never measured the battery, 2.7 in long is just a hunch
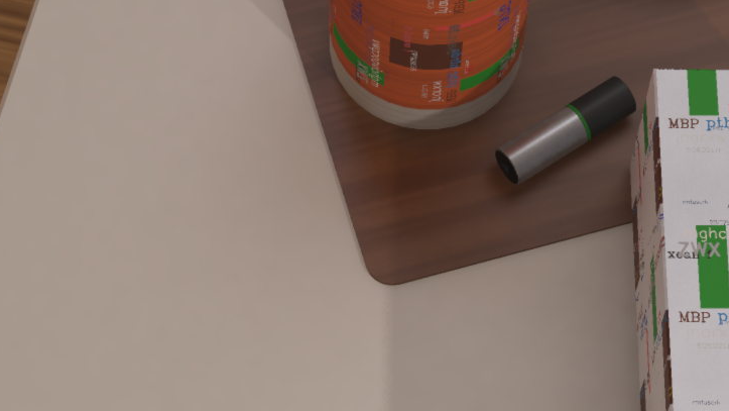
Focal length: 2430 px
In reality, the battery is 0.6 in wide.
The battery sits 32.3 in from the camera.
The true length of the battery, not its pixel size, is 2.1 in.
